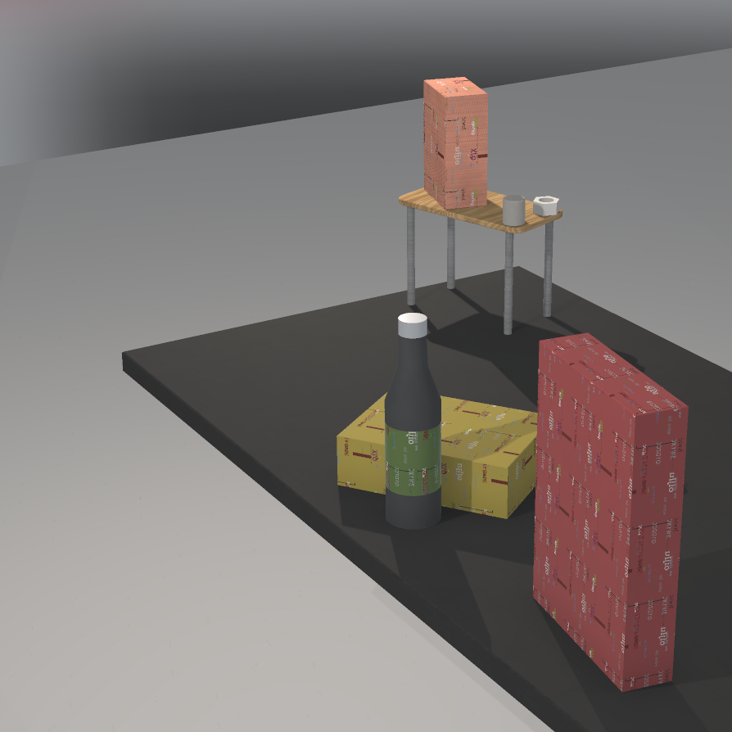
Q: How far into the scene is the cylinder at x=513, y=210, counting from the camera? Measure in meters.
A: 2.39 m
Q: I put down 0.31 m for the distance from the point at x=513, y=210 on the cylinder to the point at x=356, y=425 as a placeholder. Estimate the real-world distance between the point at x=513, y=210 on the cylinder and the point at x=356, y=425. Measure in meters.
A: 0.48 m
